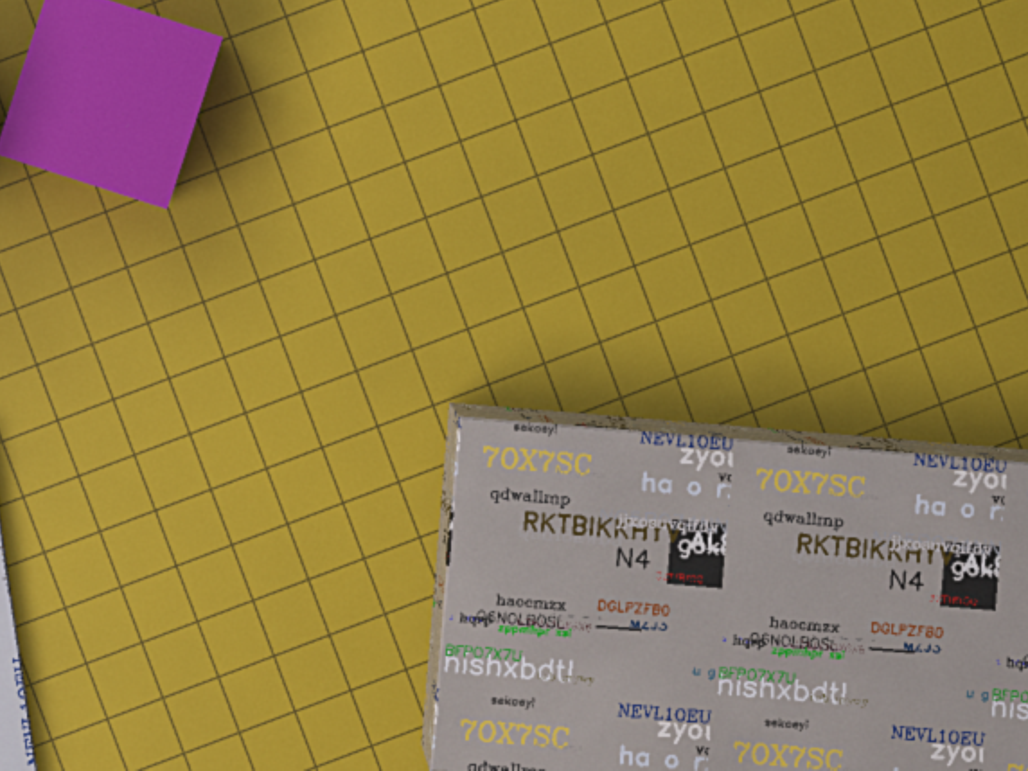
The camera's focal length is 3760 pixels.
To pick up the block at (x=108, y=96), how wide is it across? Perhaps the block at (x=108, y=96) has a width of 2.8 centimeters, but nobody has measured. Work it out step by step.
Distance ≈ 114.3 cm
Opposite edges: (24, 68), (195, 123)
Span in pixels = √((195 − 24)² + (123 − 68)²) = 180 px
Actual span = distance × span in pixels / focal length = 114.3 × 180 / 3760 = 5.5 cm
